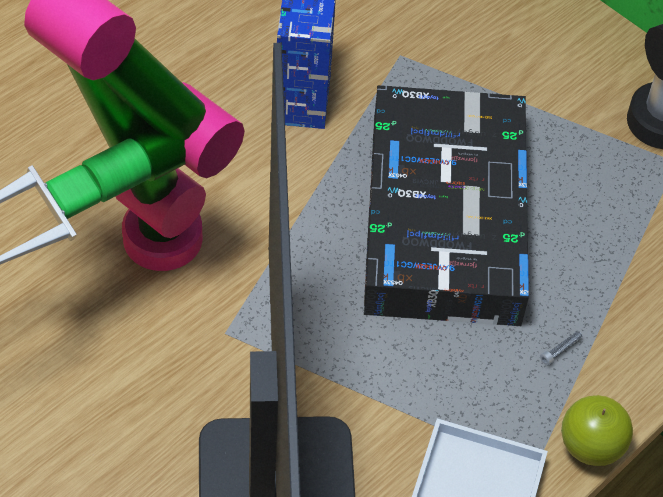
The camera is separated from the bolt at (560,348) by 1.88 m.
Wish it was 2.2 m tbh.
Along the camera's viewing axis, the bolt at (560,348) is 1.88 m out.
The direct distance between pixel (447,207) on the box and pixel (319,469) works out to 0.36 m.
